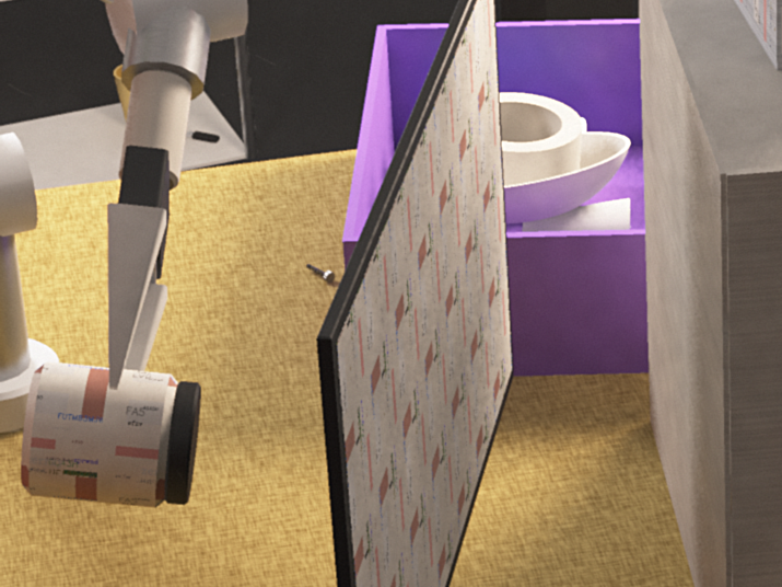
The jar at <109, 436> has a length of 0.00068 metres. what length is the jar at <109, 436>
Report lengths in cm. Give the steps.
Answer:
0.00068 metres can't be right, so I'll go by the picture.
Depth: about 203.9 cm
Endpoints: (24, 427), (195, 444)
Apparent size = sqrt((195 - 24)^2 + (444 - 427)^2) = 172 px
Focal length: about 3210 px
True size = depth * apparent size / focal length = 203.9 * 172 / 3210 = 10.9 cm
